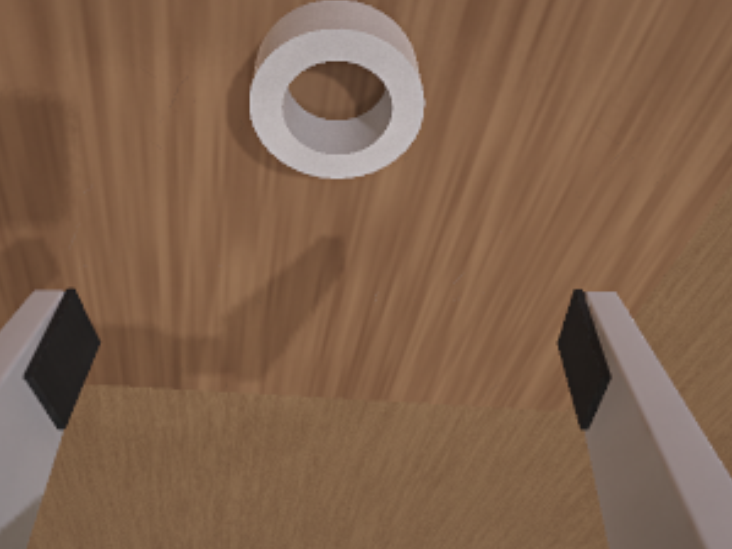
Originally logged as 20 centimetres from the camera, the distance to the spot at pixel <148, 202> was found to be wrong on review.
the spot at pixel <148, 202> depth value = 22.1 centimetres.
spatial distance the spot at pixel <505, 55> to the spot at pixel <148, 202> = 13.4 centimetres.
